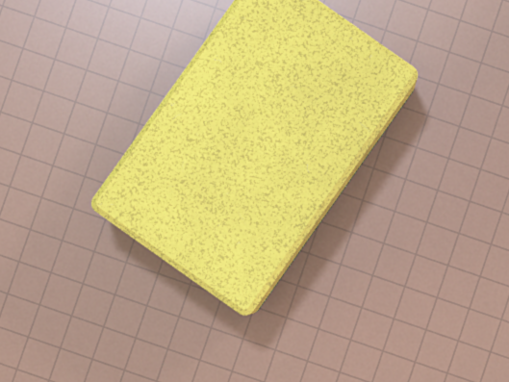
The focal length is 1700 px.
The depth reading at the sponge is 59.5 cm.
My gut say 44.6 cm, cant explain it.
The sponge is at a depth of 59.5 cm.
